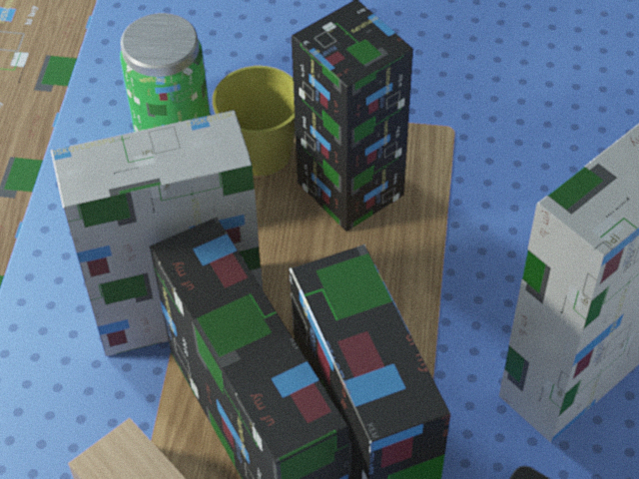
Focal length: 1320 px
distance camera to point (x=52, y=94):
2418 mm
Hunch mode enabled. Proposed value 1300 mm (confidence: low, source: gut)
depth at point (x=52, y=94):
2418 mm
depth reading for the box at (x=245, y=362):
983 mm
